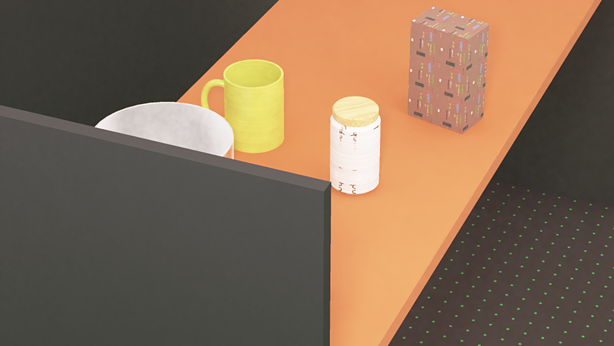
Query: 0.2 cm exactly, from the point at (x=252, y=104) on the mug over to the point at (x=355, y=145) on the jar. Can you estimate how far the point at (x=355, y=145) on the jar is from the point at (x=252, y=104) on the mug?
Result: It looks closer to 0.2 meters, so I'd double-check that 0.2 cm.
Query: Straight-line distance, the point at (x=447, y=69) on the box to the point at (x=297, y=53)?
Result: 0.4 meters
